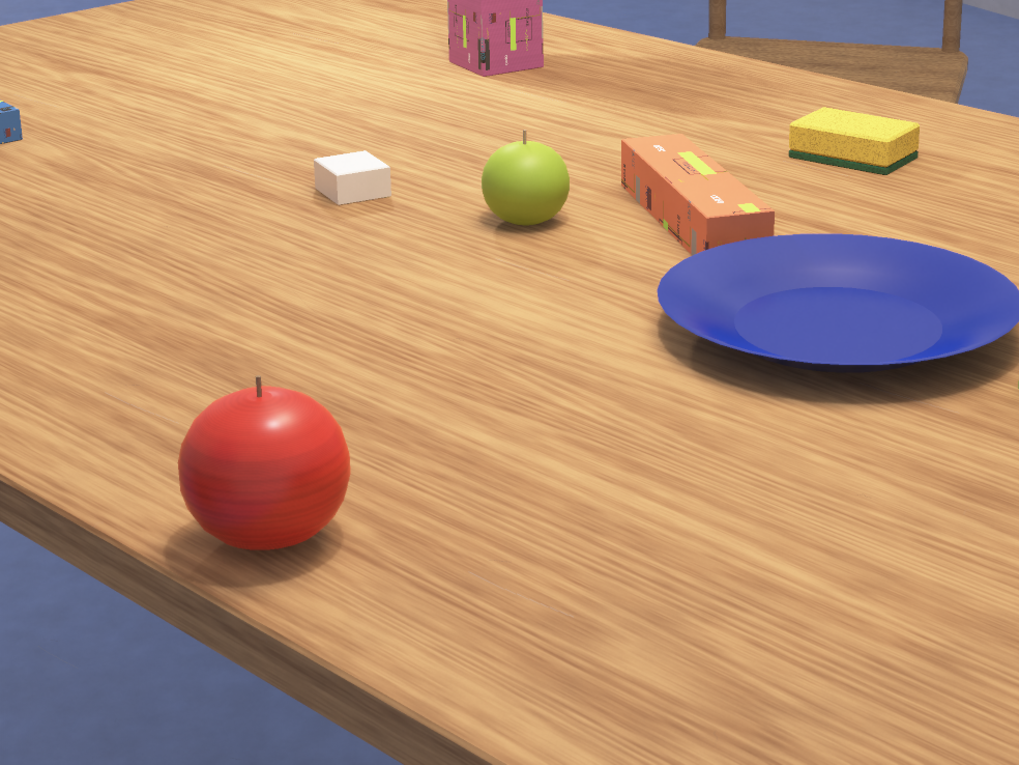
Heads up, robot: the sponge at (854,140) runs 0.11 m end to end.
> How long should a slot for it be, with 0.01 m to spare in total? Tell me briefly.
That comes to 0.12 m.
